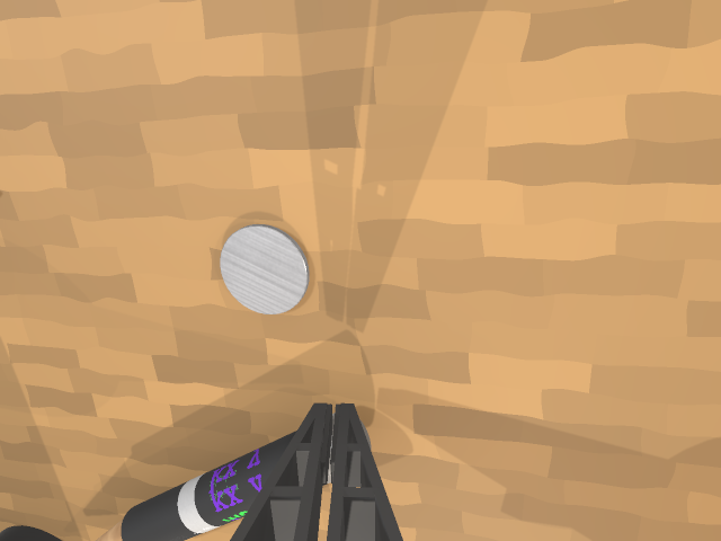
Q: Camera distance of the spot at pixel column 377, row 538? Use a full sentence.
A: The scene depth at the spot at pixel column 377, row 538 is 0.103 m.
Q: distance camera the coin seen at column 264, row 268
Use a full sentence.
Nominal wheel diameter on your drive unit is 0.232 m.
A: The depth of the coin seen at column 264, row 268 is 0.135 m.
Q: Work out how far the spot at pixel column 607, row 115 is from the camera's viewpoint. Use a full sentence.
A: The scene depth at the spot at pixel column 607, row 115 is 0.104 m.
